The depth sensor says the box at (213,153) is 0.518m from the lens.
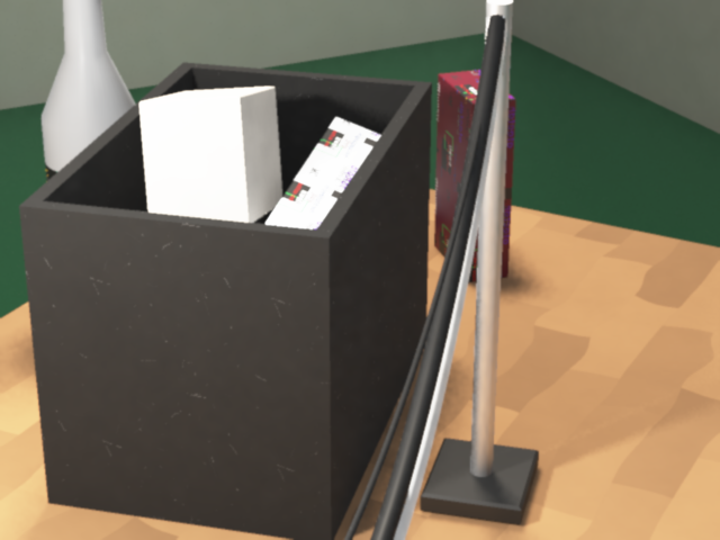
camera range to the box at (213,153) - 0.518m
